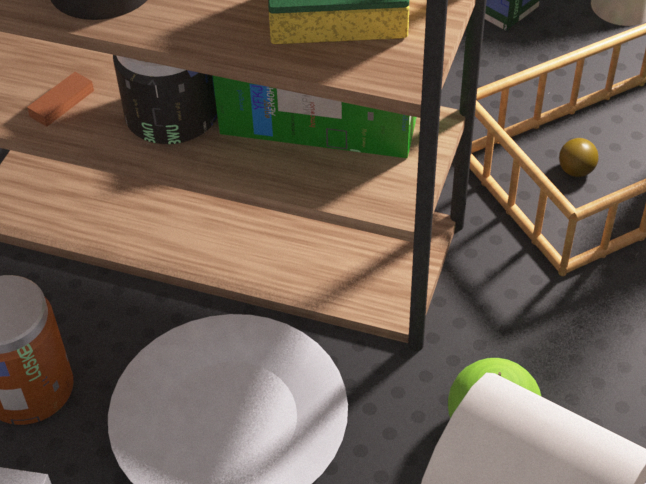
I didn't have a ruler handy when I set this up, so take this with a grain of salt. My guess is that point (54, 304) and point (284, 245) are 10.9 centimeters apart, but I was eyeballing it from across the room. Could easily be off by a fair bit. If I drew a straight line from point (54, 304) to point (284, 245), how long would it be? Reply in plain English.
Straight line: 22.8 centimeters.
